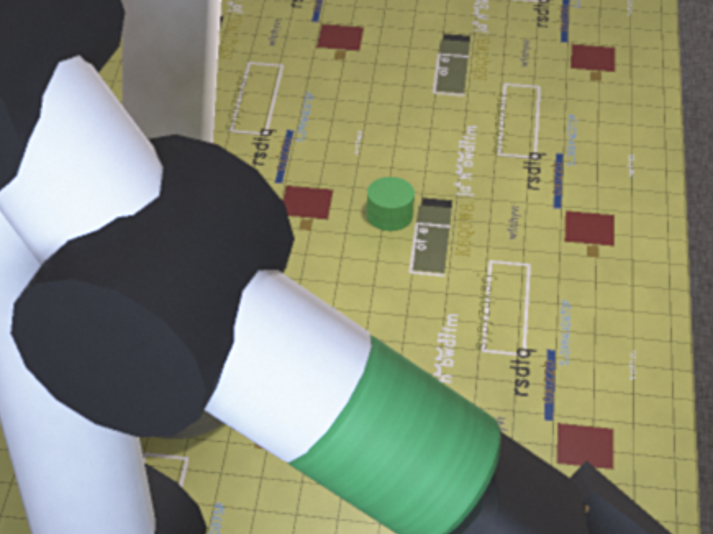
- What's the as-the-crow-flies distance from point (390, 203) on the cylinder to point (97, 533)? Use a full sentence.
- Point (390, 203) on the cylinder and point (97, 533) are 51.5 centimeters apart.
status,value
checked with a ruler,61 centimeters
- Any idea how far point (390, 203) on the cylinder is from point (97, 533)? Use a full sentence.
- Measured in 3D, the distance from point (390, 203) on the cylinder to point (97, 533) is 61 centimeters.
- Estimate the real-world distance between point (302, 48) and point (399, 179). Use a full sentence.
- The vector from point (302, 48) to point (399, 179) has a length of 23.7 centimeters.
